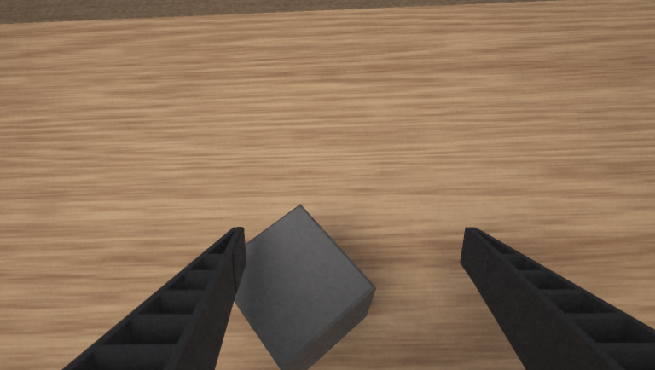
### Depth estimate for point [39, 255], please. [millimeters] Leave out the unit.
216

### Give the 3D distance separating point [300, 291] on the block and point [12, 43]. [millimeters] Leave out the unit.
355

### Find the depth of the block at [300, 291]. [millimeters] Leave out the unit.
146

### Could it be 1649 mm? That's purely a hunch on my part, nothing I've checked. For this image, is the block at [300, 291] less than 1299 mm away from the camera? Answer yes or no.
yes

